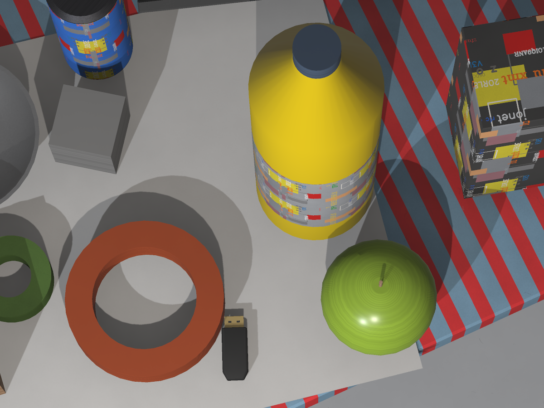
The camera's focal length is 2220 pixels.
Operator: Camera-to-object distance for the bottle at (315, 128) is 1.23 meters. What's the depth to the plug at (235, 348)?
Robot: The distance between the lens and the plug at (235, 348) is 1.41 meters.
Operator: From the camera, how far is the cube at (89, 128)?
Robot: The camera depth at the cube at (89, 128) is 1.42 meters.
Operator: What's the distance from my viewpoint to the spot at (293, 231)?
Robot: Relative to the camera, the spot at (293, 231) sits at a depth of 1.43 meters.
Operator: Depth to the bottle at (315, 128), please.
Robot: Along the camera's viewing axis, the bottle at (315, 128) is 1.23 meters out.
